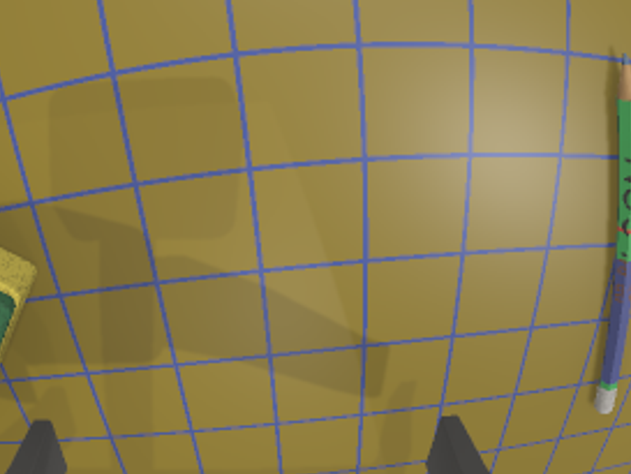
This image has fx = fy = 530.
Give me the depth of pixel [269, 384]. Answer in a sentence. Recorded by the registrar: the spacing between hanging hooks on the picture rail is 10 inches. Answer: Pixel [269, 384] sits 6.1 inches from the camera.
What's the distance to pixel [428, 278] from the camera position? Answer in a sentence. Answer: The distance from the camera to pixel [428, 278] is 5.8 inches.
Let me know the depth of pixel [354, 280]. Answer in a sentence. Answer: Pixel [354, 280] is at a depth of 5.7 inches.
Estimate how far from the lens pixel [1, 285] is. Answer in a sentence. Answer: Pixel [1, 285] is at a depth of 4.4 inches.
